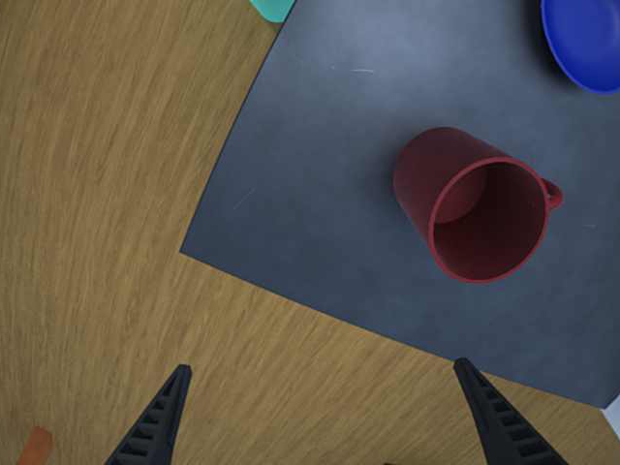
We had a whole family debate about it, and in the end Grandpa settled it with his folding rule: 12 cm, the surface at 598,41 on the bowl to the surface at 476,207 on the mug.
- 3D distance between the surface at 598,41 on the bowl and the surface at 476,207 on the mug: 12 cm
